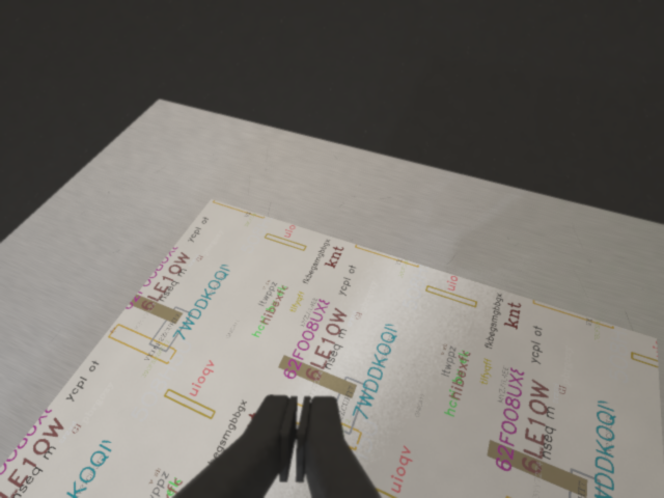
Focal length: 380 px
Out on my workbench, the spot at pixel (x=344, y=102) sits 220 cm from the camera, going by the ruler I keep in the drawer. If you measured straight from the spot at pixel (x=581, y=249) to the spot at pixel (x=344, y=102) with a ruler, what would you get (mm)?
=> 2051 millimeters.
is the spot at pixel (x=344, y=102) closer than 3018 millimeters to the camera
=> Yes.
